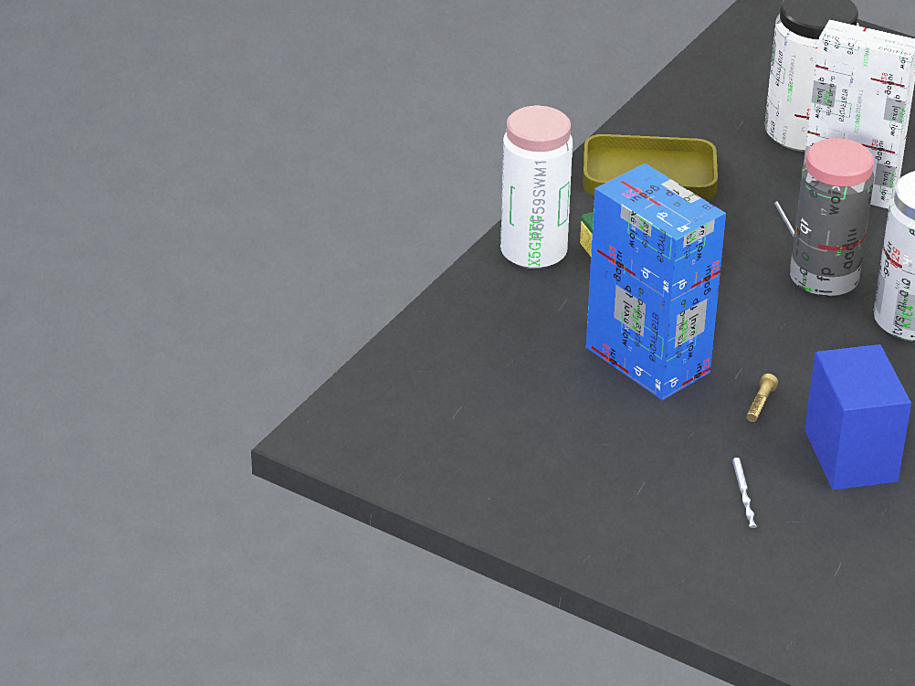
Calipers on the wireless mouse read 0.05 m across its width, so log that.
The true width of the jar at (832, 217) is 0.06 m.
